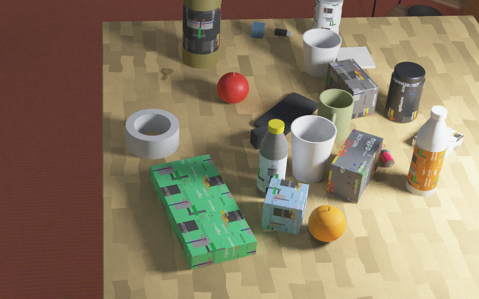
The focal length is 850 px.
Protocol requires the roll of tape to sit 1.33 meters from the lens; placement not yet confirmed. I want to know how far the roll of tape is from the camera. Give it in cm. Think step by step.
Real span ≈ 10.6 cm
Edge pixels: (126, 133), (178, 133)
Span in the image = 178 − 126 = 52 px
Distance = focal length × real span ÷ span in the image = 850 × 10.6 ÷ 52 = 173.3 cm
